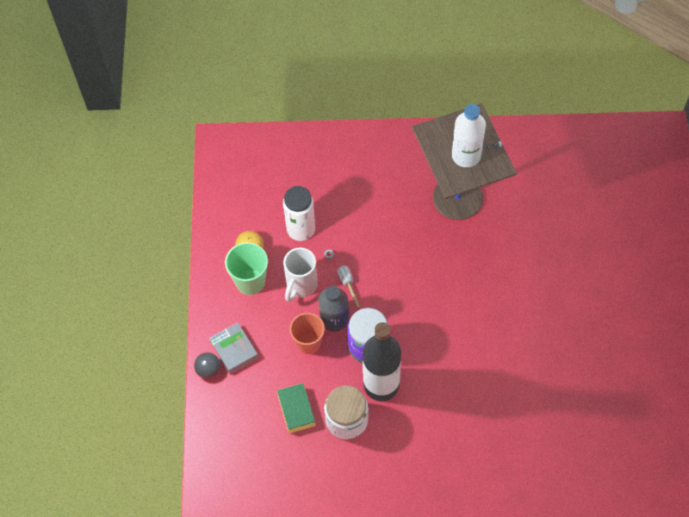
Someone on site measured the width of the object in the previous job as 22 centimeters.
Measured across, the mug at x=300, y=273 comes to 7 centimeters.
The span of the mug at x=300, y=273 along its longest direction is 11 centimeters.
